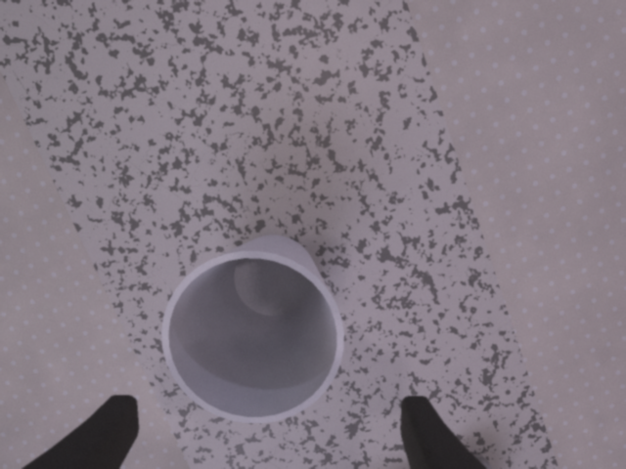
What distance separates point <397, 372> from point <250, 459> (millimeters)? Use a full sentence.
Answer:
The vector from point <397, 372> to point <250, 459> has a length of 117 millimetres.
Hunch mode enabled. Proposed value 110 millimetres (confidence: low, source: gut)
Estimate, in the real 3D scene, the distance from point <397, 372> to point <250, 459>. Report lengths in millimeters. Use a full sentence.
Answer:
In the real scene, point <397, 372> and point <250, 459> are separated by 117 millimetres, point to point.
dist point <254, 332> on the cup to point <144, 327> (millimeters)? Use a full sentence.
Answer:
Going straight from point <254, 332> on the cup to point <144, 327> covers 81 millimetres.
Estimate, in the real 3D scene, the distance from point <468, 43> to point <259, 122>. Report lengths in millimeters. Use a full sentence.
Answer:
The vector from point <468, 43> to point <259, 122> has a length of 130 millimetres.
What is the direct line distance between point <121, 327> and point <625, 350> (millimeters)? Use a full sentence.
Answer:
A string stretched from point <121, 327> to point <625, 350> would measure 327 millimetres.
